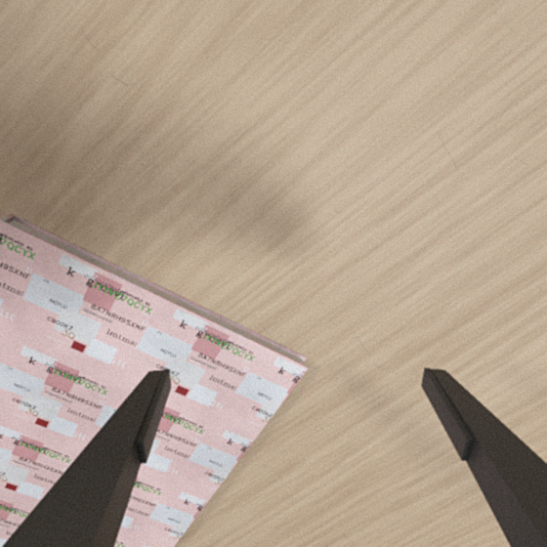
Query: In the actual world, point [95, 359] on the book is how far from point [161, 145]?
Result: 116mm
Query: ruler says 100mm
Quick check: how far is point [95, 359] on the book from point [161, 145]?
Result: 100mm
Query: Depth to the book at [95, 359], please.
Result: 185mm
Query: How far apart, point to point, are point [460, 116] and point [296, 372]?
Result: 127mm
